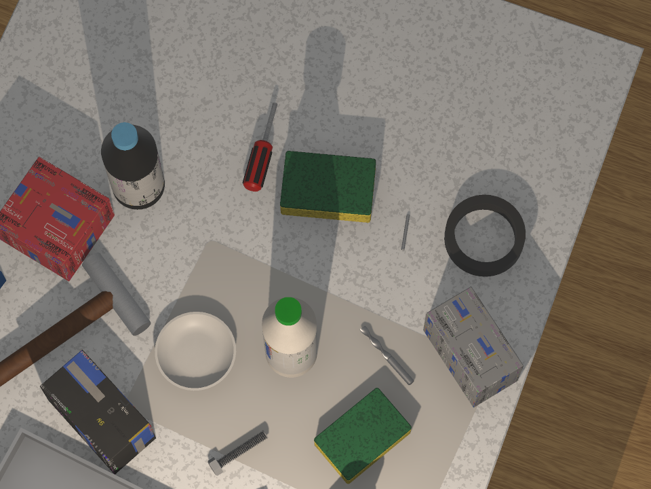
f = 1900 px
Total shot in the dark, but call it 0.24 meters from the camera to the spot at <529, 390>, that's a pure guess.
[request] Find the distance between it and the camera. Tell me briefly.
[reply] 3.03 meters or so.
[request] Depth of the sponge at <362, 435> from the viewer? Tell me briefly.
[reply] 2.25 meters, roughly.
